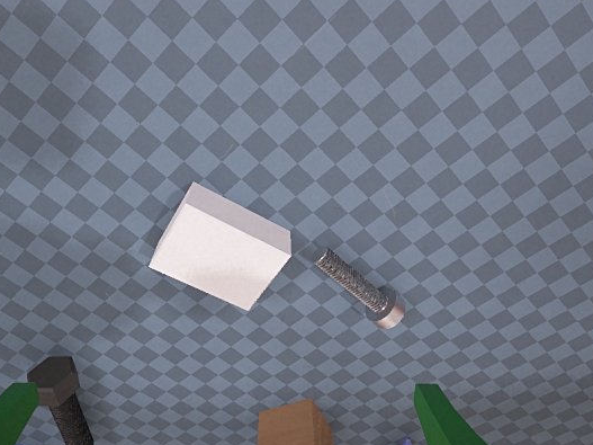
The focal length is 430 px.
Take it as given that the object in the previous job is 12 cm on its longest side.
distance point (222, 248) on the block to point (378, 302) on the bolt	6.6 cm
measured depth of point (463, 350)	20.2 cm
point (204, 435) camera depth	23.3 cm
